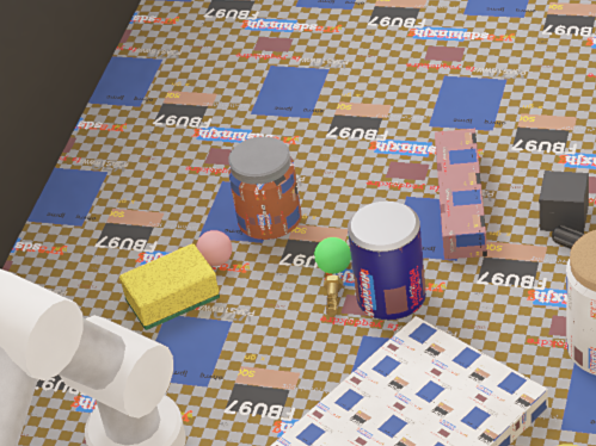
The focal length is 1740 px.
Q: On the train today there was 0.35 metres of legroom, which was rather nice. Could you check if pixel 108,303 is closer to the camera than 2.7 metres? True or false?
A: true
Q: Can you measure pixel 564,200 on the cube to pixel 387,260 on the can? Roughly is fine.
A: ~0.2 metres
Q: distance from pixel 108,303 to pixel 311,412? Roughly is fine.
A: ~0.3 metres
